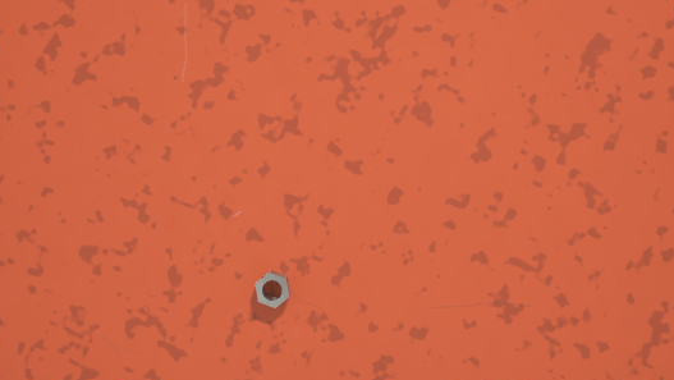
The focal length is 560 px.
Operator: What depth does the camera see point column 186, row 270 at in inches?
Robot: 9.2 inches
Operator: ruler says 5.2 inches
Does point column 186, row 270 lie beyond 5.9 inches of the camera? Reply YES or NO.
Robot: NO
